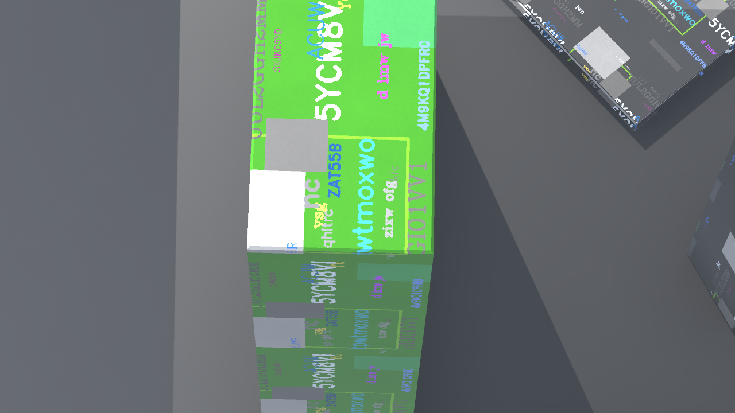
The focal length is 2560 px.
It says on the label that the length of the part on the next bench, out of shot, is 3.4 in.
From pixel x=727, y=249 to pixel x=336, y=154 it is 11.3 in.
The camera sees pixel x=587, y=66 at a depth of 42.6 in.
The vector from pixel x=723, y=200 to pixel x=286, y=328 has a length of 8.9 in.
